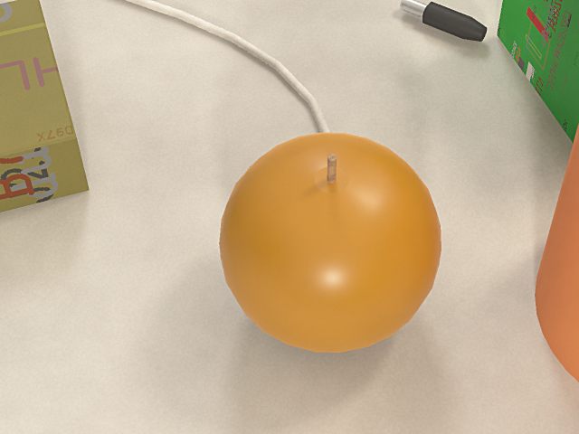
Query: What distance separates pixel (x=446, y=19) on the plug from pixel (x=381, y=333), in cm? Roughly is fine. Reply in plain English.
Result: Looks like 15 cm.
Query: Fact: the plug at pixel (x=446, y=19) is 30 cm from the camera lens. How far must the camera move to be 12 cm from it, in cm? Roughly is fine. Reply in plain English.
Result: Going by the figure you gave, it's 18 cm.
